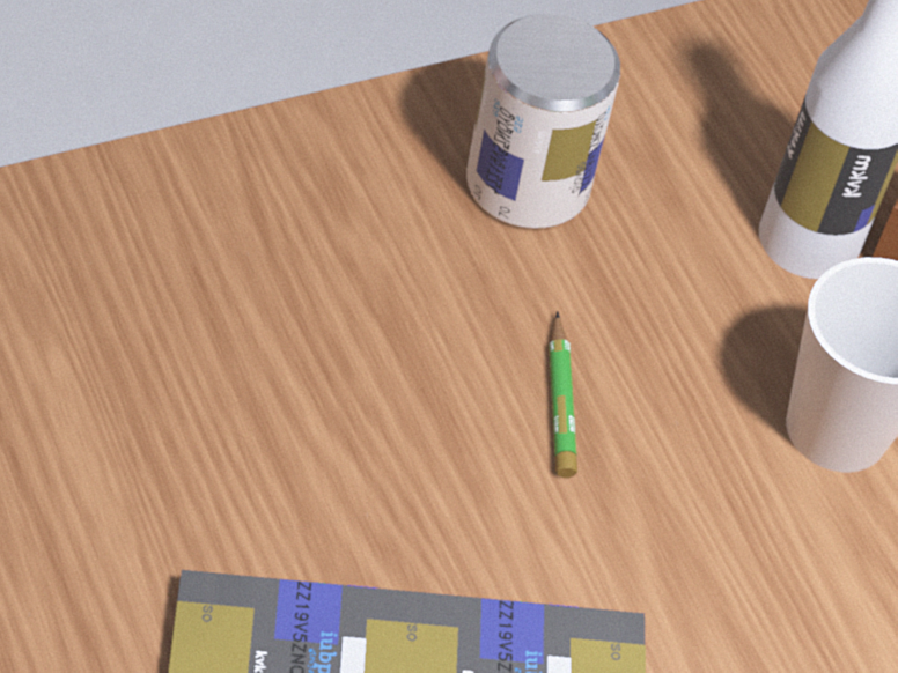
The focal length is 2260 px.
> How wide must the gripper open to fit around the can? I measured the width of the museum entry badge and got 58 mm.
71 mm
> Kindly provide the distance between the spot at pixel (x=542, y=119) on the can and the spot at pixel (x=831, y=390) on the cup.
216 mm
